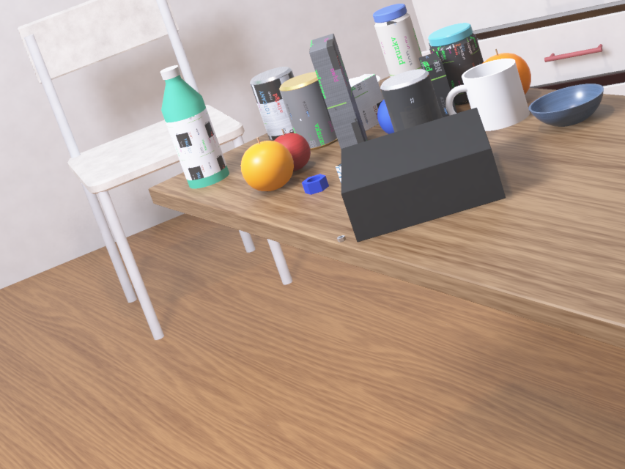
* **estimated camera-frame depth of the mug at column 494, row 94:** 2.1 metres
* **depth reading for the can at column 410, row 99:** 2.1 metres
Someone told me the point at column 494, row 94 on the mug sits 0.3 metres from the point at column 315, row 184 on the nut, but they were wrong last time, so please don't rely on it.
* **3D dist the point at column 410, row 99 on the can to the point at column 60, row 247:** 2.88 metres
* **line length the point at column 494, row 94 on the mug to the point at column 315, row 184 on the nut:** 0.29 metres
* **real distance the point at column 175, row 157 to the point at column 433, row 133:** 1.89 metres
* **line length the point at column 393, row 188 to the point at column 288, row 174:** 0.37 metres
